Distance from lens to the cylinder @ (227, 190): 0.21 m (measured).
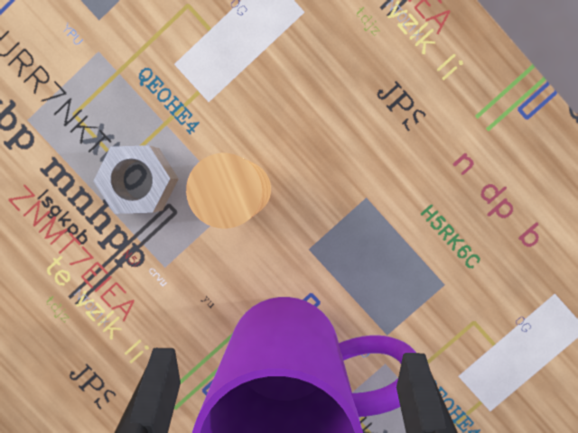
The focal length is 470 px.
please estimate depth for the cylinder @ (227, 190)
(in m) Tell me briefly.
The depth is 0.21 m.
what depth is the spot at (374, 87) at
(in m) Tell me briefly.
Depth: 0.282 m.
